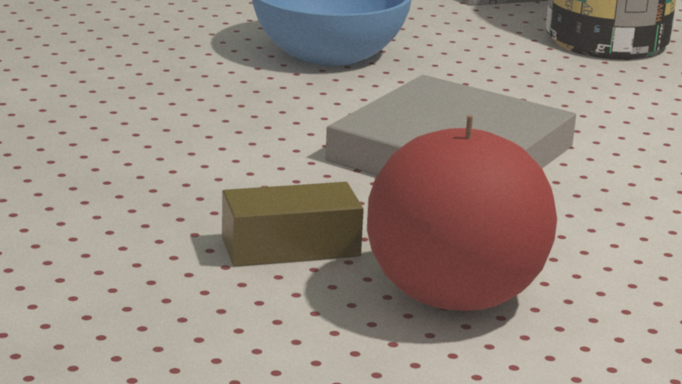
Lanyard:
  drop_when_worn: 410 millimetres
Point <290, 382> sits 565 millimetres from the camera.
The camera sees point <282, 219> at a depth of 647 millimetres.
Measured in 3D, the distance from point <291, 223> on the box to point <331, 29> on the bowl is 246 millimetres.
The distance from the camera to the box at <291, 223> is 649 millimetres.
